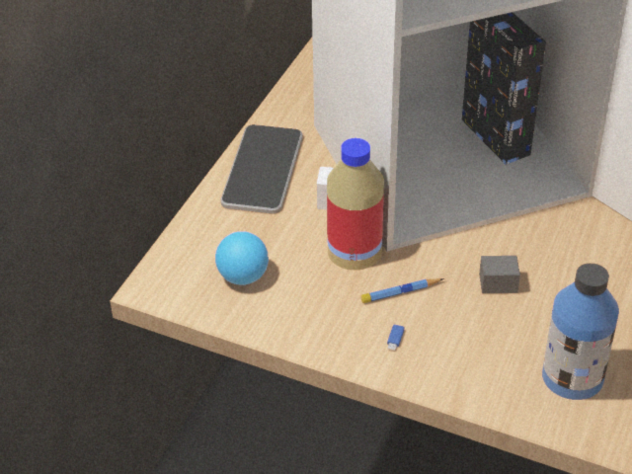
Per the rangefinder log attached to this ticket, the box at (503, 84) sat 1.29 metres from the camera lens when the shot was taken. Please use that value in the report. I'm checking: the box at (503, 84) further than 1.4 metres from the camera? Nope
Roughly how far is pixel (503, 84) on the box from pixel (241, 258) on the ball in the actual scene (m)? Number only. 0.32
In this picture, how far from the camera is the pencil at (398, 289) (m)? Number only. 1.21
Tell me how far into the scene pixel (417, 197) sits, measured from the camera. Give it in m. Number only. 1.31
